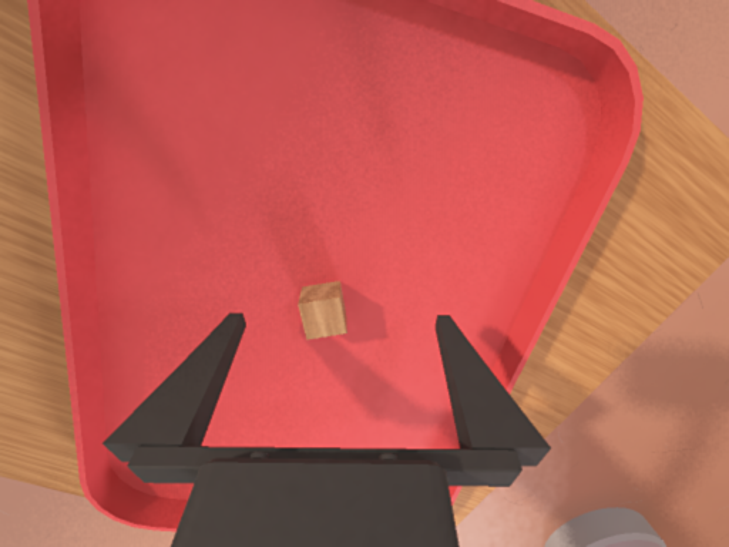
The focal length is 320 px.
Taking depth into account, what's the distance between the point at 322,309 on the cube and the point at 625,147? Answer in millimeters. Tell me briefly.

Just about 142 mm.

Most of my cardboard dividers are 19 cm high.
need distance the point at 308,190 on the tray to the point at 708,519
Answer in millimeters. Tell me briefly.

Close to 423 mm.

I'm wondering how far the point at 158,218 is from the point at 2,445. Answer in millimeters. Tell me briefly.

Approximately 178 mm.

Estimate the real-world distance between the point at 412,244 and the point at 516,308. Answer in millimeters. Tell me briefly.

Roughly 70 mm.

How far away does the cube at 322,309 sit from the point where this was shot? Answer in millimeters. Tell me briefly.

144 mm from the camera.

